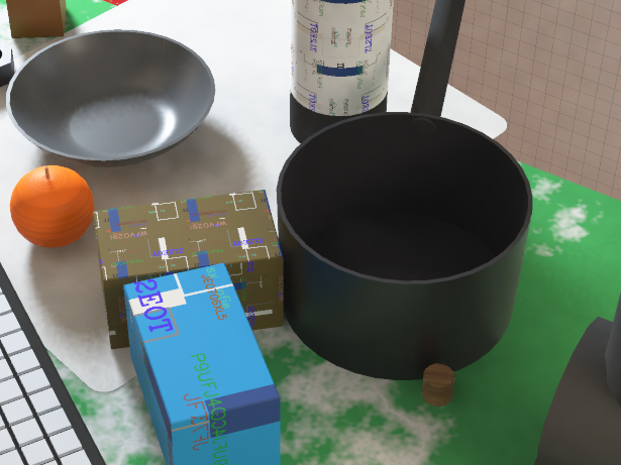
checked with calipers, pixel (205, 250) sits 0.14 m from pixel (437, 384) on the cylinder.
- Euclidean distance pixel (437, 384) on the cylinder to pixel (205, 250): 0.14 m
